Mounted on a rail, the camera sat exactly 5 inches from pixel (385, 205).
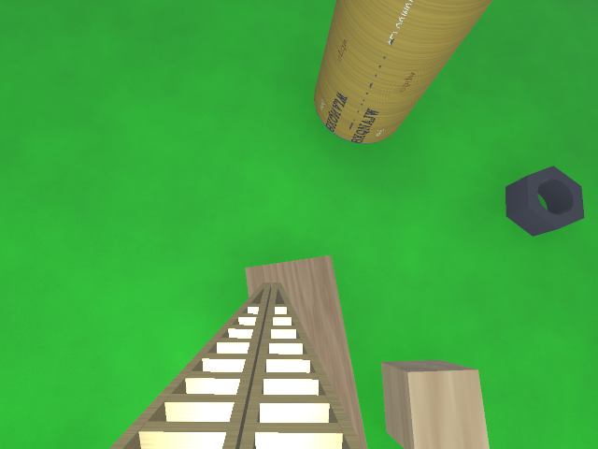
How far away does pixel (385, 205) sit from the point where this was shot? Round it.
5 inches
